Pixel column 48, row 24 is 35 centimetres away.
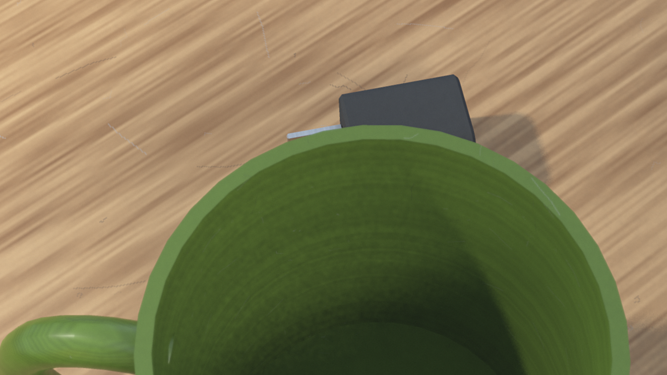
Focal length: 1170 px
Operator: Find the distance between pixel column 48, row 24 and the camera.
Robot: 35 centimetres.
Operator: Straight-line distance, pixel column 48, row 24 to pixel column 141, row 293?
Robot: 9.4 centimetres.
